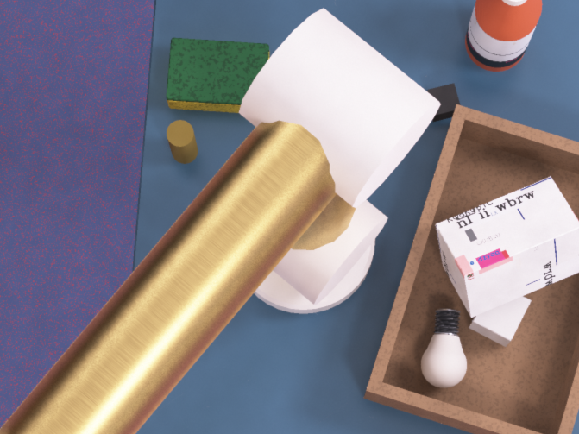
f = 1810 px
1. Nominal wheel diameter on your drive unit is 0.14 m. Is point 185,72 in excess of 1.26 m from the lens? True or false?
True.
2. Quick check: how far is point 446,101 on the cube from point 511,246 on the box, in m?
0.2 m.
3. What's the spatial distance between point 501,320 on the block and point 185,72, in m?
0.41 m.
